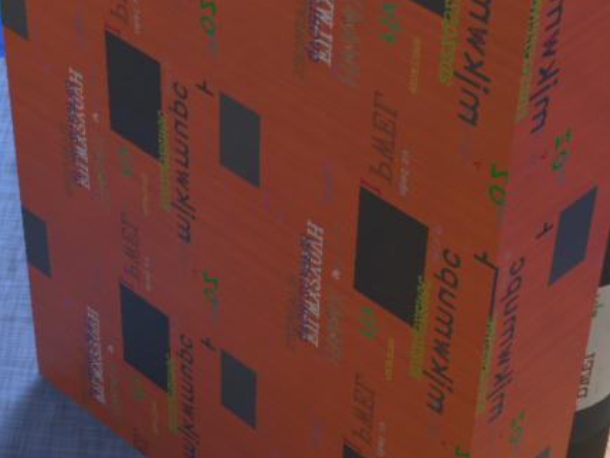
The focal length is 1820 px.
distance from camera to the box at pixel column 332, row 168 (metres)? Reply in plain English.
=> Relative to the camera, the box at pixel column 332, row 168 sits at a depth of 0.508m.
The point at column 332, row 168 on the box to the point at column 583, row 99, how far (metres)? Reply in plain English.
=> The distance from the point at column 332, row 168 on the box to the point at column 583, row 99 is 0.076m.
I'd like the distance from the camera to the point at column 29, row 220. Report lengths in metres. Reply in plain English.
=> Relative to the camera, the point at column 29, row 220 sits at a depth of 0.651m.
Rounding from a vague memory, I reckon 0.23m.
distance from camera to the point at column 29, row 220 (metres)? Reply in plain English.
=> The range from the camera to the point at column 29, row 220 is 0.651m.
